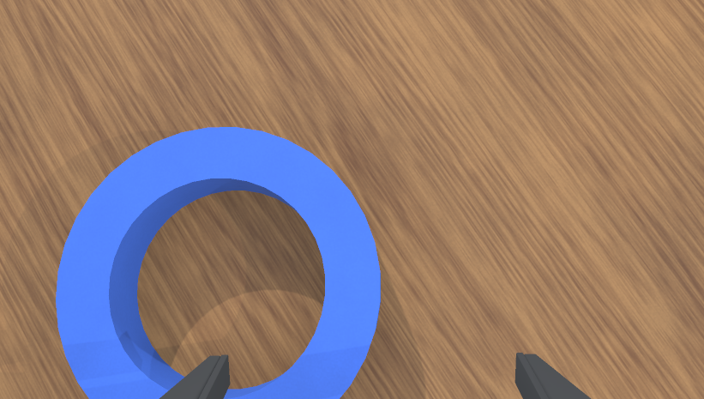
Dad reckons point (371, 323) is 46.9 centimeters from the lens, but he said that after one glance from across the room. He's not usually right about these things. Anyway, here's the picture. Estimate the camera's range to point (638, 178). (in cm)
22.7 cm.

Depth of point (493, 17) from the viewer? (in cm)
24.1 cm.

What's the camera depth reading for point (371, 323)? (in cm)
19.9 cm.

